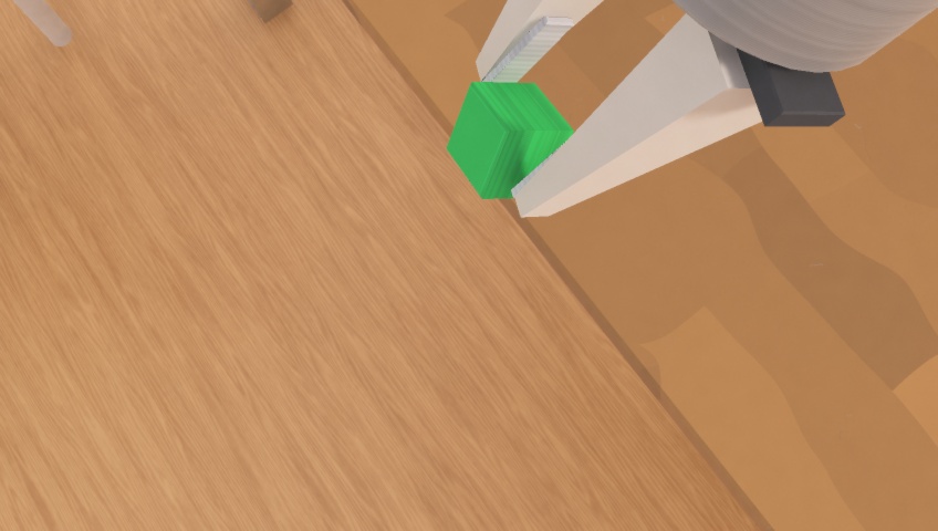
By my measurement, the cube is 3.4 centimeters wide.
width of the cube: 3.4 centimeters
